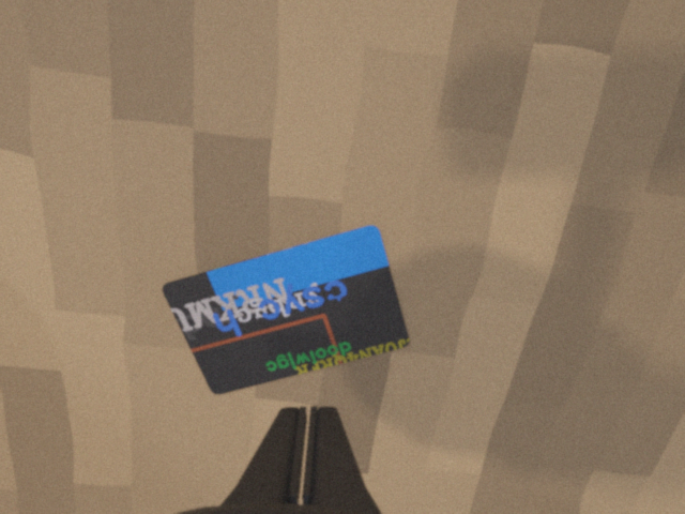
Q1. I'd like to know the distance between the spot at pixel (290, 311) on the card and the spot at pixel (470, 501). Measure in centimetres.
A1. about 13.2cm

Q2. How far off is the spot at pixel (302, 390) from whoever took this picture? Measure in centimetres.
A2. about 19.7cm

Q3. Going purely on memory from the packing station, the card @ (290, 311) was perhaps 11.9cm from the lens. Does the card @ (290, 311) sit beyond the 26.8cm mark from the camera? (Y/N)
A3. N

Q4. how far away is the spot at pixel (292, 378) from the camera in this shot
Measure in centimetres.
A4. about 19.5cm

